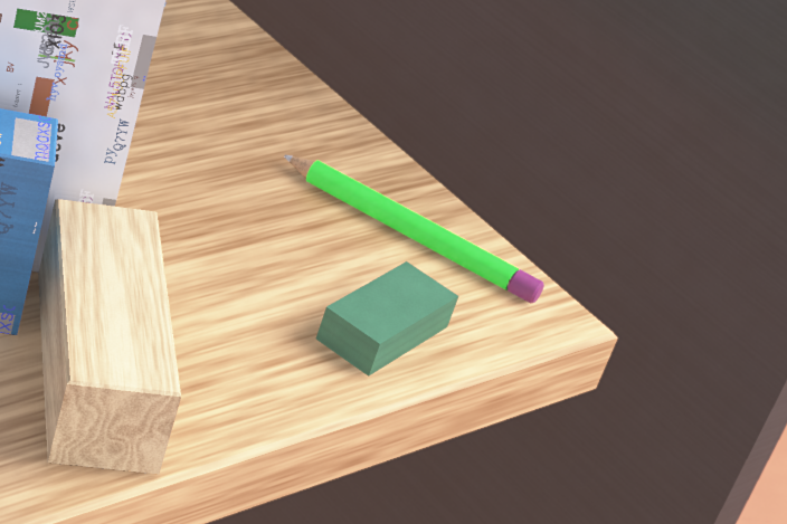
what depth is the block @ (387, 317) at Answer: 0.75 meters
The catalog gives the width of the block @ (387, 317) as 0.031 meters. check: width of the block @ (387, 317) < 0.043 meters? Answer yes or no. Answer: yes
